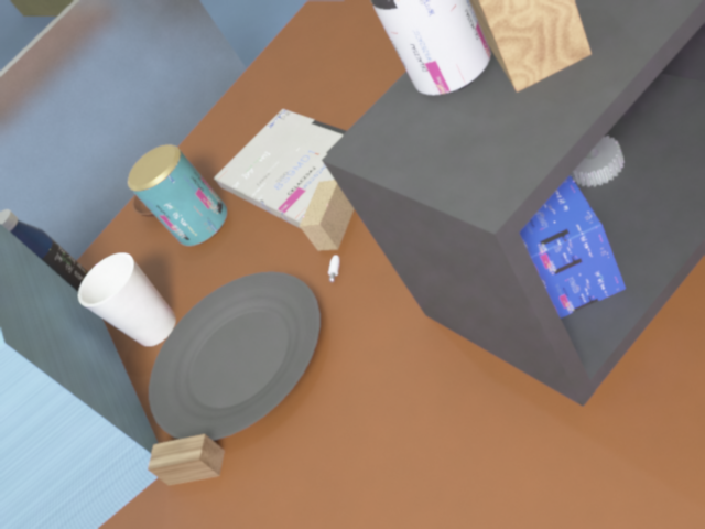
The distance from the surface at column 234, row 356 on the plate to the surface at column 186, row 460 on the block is 13.5cm.
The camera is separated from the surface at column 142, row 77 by 146.7cm.
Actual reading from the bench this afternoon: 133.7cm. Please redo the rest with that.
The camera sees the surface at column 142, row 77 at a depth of 133.7cm.
